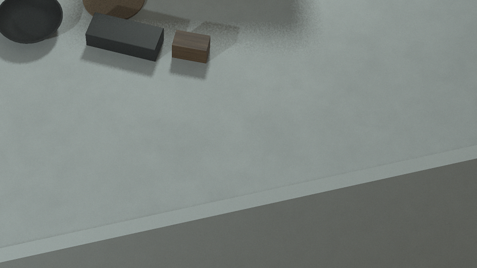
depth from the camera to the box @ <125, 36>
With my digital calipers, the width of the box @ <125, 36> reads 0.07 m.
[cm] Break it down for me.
Real size ≈ 7.0 cm (given)
Opposite edges: (120, 53), (128, 20)
Size in pixels = √((128 - 120)² + (53 - 20)²) = 34 px
Focal length ≈ 1140 px
Depth = focal length · real size / size in pixels = 1140 · 7.0 / 34 = 234.7 cm
